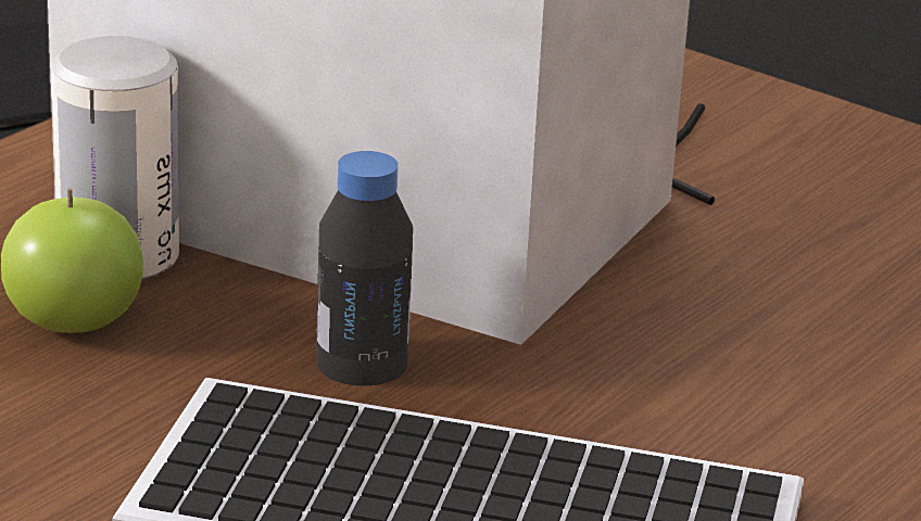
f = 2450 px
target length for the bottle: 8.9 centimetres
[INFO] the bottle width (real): 4.6 centimetres
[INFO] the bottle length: 12.1 centimetres
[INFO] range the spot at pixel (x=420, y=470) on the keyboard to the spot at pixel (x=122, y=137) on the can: 26.5 centimetres
